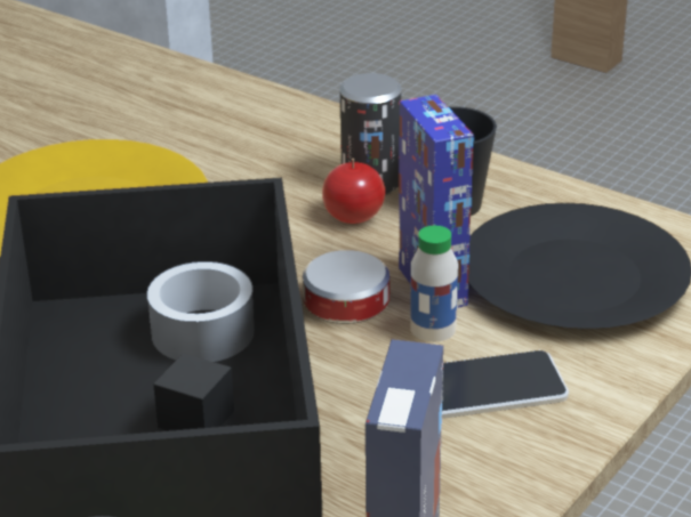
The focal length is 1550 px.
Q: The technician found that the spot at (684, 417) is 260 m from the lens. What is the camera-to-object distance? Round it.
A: That 260 m doesn't fit this picture. I'd estimate 2.5 m.
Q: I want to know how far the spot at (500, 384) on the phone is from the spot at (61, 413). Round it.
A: Estimated: 0.4 m.
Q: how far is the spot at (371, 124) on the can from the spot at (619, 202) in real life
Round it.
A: ~0.3 m
